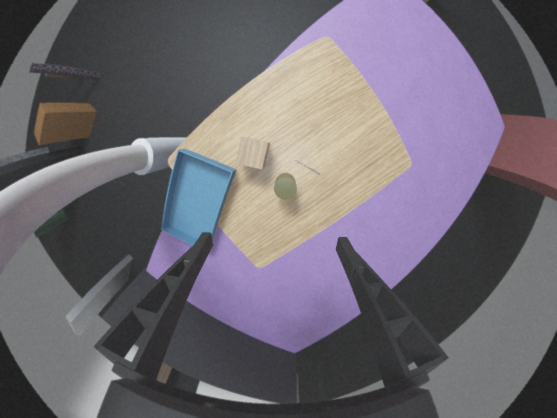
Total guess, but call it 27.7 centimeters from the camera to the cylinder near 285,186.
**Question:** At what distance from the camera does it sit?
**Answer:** roughly 33.7 centimeters

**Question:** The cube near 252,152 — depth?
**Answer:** roughly 32.2 centimeters

